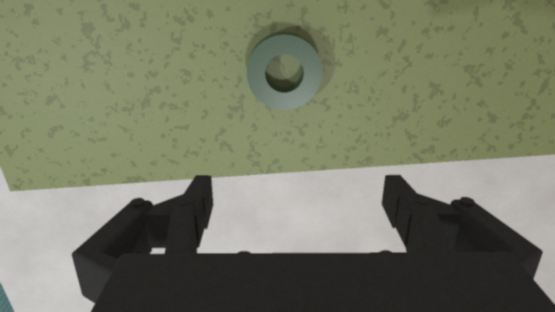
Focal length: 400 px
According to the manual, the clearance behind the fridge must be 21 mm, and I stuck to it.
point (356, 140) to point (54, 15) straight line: 280 mm
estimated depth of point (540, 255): 113 mm
